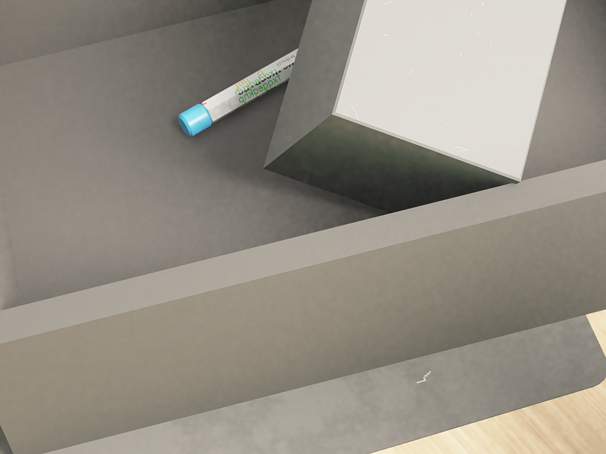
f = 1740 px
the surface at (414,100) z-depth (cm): 58
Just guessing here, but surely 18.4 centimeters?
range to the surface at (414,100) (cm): 58
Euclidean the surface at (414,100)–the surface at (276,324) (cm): 9.1
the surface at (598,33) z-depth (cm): 72
